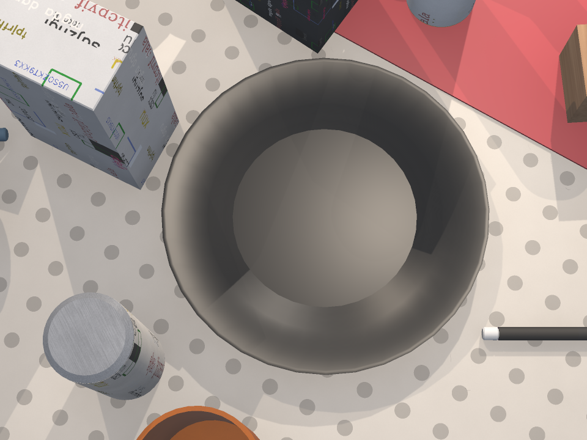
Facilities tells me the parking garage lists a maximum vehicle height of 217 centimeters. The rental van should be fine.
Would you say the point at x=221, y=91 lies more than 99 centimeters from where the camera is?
nope
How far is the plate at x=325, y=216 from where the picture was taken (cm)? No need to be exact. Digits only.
73
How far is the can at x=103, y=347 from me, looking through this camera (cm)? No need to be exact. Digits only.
58
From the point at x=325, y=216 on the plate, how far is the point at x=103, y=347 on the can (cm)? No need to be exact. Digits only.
21
